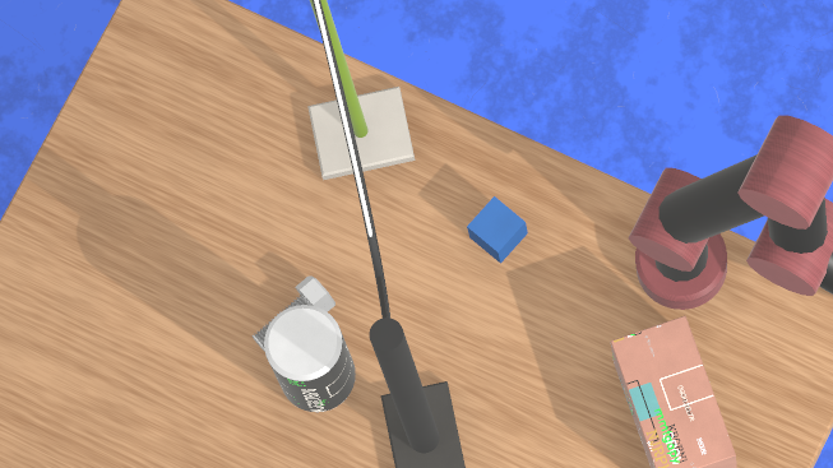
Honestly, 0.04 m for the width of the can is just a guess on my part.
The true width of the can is 0.07 m.
